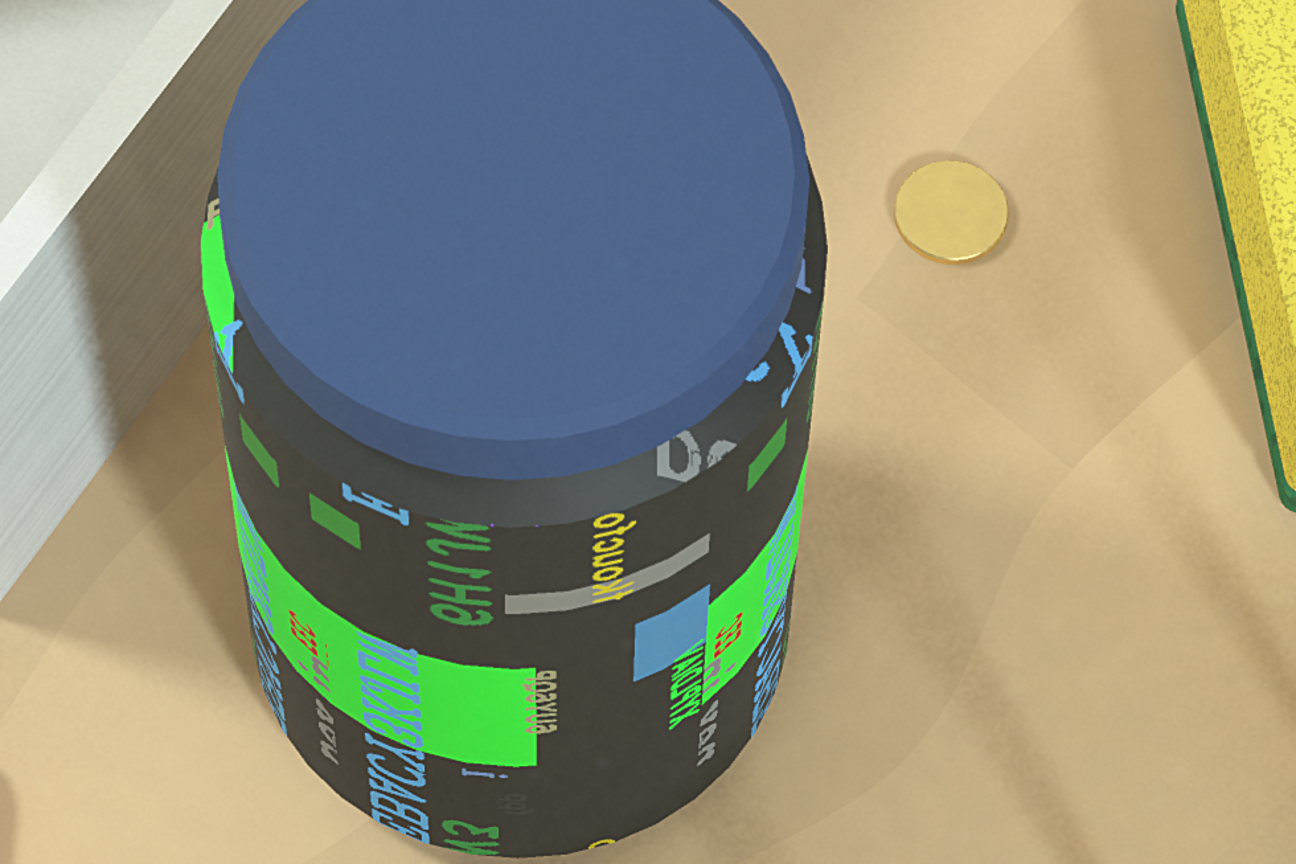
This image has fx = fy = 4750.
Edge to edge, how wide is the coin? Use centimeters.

2 centimetres.

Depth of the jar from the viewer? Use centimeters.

59 centimetres.

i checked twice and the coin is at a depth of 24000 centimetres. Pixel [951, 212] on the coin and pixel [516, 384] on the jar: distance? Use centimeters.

18 centimetres.

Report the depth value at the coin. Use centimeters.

Roughly 76 centimetres. The 24000 centimetres figure must have the wrong number or unit.

